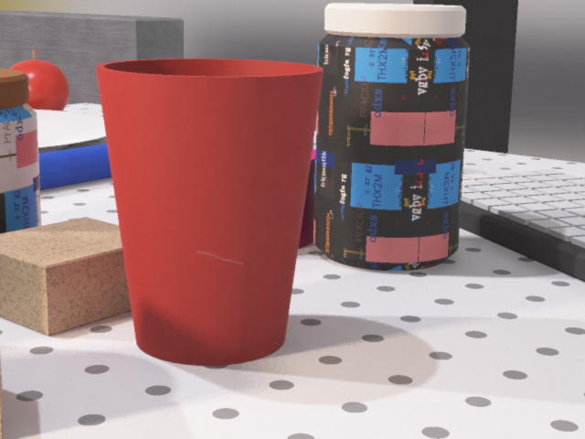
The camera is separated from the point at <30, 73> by 984 millimetres.
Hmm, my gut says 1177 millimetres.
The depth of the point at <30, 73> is 984 millimetres.
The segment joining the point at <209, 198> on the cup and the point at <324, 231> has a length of 169 millimetres.
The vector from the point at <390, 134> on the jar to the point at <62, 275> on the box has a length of 175 millimetres.
